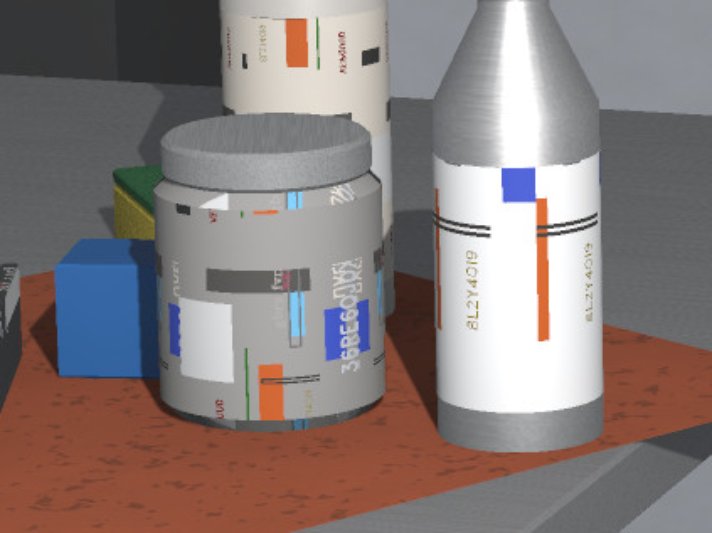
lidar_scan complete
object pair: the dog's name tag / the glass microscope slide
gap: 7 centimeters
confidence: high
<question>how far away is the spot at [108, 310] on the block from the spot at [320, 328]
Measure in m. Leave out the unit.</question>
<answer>0.12</answer>
